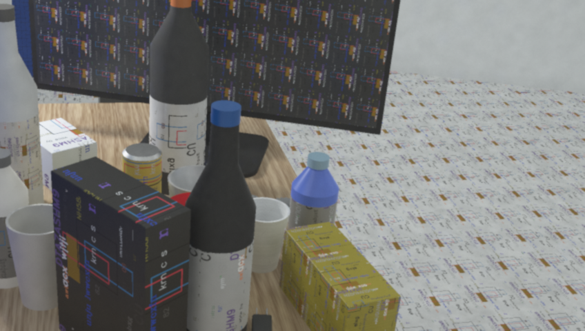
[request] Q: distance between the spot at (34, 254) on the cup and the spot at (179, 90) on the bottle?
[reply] around 35.8 cm
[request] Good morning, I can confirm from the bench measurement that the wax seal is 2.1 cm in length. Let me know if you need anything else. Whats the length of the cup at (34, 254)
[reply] around 12.6 cm
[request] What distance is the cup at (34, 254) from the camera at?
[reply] around 88.8 cm
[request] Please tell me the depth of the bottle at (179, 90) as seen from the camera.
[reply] around 114.5 cm
